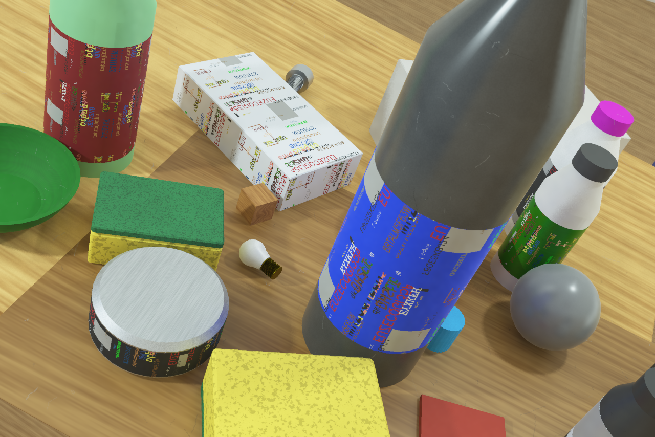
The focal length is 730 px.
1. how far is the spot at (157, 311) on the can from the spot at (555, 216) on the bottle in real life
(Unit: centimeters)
around 30.5 cm
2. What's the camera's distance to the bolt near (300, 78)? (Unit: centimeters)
around 71.4 cm
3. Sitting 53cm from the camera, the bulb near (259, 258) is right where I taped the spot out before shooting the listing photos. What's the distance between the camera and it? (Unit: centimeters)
53 cm
